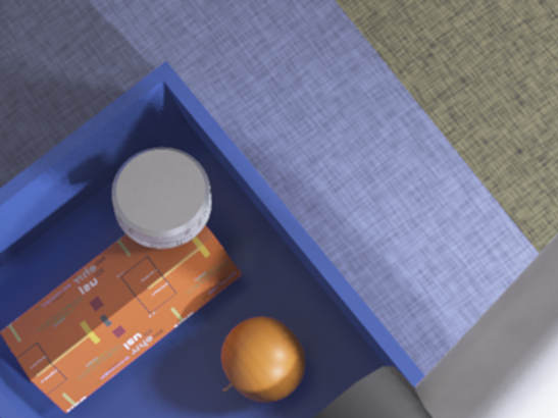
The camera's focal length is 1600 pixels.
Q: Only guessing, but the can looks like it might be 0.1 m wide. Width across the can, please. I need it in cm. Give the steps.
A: Depth ~ 138.7 cm
Opposite edges: (112, 198), (210, 198)
Apparent size = 210 - 112 = 98 px
Real size = depth * apparent size / focal length = 138.7 * 98 / 1600 = 8.5 cm
